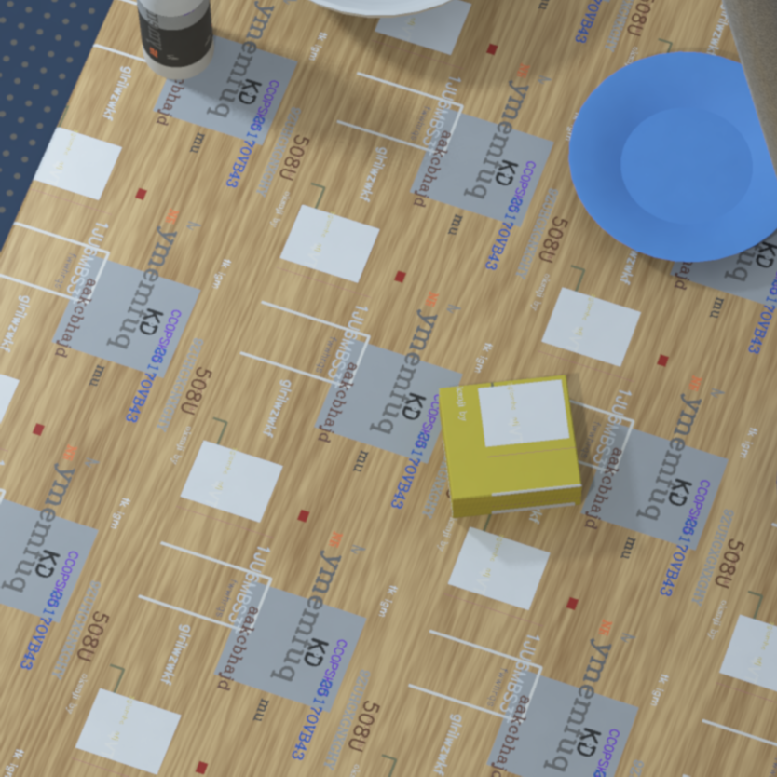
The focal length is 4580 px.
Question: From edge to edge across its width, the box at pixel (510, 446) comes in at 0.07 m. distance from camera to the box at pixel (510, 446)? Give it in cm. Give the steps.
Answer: True size = 7.0 cm (from the question)
Opposite edges: (444, 453), (574, 439)
Size in pixels = √((574 − 444)² + (453 − 439)²) = 131 px
Depth = focal length × true size / size in pixels = 4580 × 7.0 / 131 = 244.7 cm
